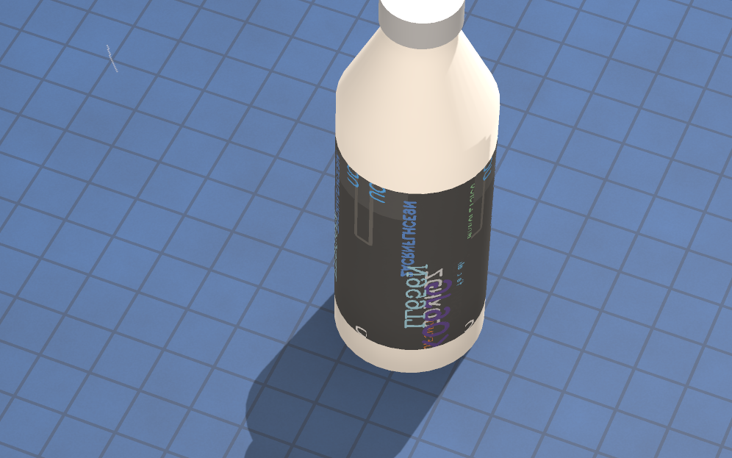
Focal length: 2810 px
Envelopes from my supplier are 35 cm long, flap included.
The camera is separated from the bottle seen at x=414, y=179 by 100.3 cm.
